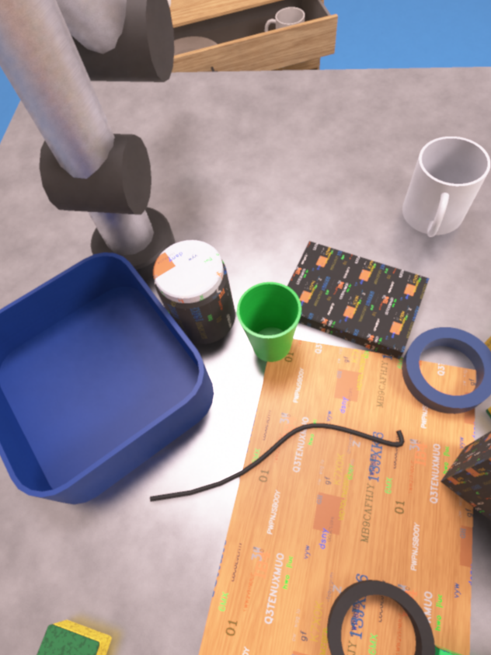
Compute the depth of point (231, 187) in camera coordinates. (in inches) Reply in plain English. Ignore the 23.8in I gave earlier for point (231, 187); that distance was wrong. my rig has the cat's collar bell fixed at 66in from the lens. Around 28.9in.
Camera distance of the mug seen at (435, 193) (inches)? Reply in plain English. It's about 23.3in away.
